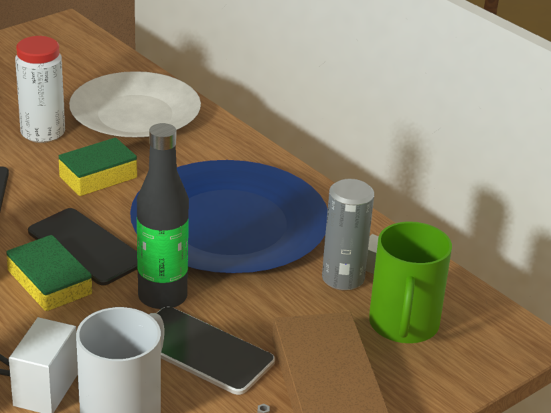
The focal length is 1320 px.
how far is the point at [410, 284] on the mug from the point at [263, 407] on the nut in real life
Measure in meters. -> 0.2
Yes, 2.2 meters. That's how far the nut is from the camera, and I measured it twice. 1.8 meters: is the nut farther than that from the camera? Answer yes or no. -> Yes
